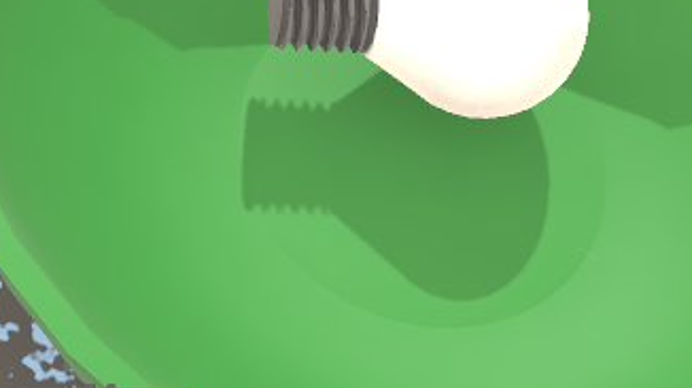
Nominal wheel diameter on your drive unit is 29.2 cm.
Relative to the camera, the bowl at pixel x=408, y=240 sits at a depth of 19 cm.
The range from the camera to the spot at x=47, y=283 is 12.2 cm.
